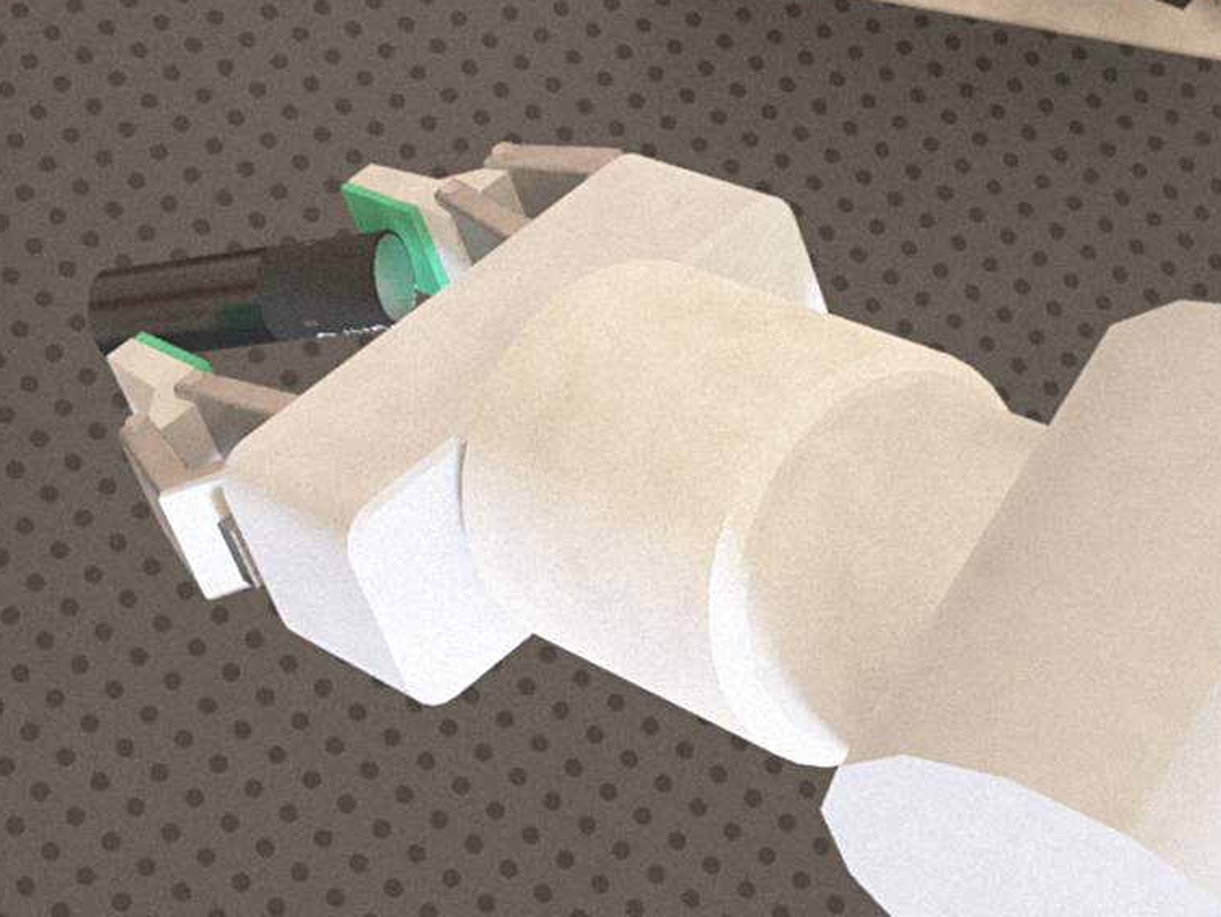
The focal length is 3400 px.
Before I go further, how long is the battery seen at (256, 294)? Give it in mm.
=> The overall length of the battery seen at (256, 294) works out to 73 mm.
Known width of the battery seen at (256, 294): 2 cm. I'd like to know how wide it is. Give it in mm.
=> The battery seen at (256, 294) has a width of 20 mm.
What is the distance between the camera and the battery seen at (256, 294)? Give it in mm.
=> Relative to the camera, the battery seen at (256, 294) sits at a depth of 721 mm.
